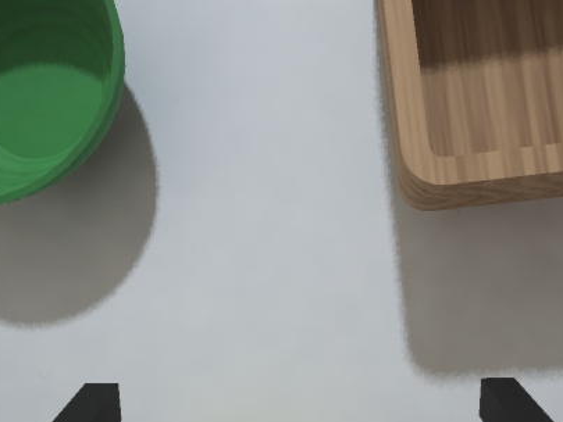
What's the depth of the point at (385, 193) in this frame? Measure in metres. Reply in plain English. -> The range from the camera to the point at (385, 193) is 0.183m.
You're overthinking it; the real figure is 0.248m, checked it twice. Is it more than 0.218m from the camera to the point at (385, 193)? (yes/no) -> Yes
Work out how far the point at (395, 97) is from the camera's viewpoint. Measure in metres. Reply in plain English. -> Relative to the camera, the point at (395, 97) sits at a depth of 0.19m.
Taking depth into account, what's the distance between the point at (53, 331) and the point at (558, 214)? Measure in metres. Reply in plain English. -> Between the point at (53, 331) and the point at (558, 214), the distance is 0.26m.
